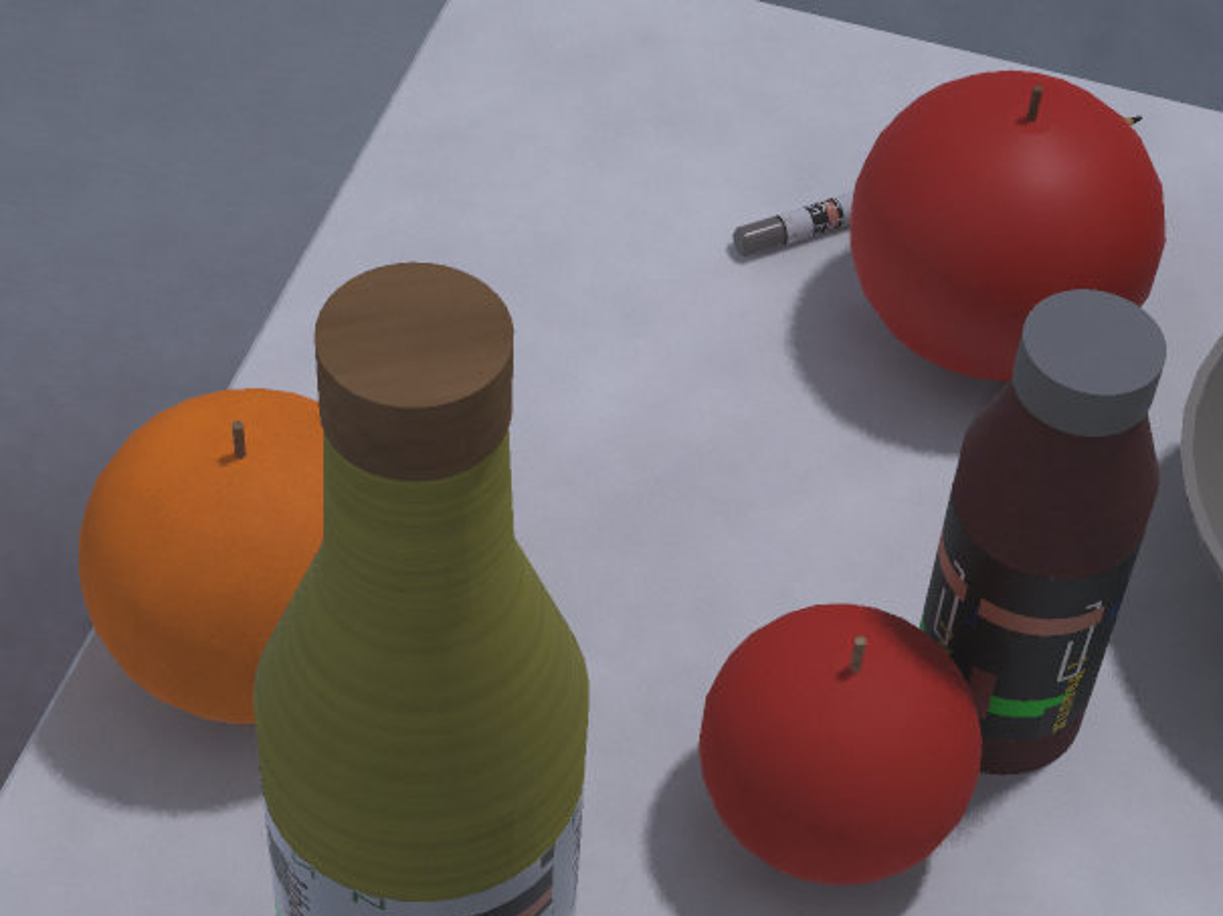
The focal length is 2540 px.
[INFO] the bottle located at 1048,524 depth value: 54 centimetres
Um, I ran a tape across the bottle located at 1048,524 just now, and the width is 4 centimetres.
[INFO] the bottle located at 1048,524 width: 4 centimetres
